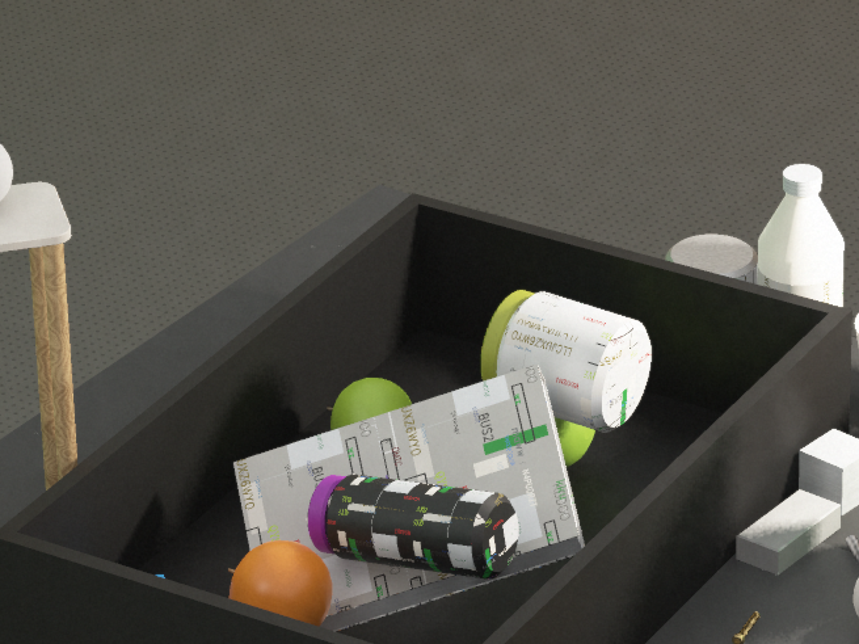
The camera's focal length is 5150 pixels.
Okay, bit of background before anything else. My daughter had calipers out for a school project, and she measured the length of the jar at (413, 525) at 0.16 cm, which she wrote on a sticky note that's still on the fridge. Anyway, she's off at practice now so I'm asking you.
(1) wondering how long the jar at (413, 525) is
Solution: 0.16 cm can't be right. It looks like about 0.16 m.
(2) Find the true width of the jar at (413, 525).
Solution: 0.06 m
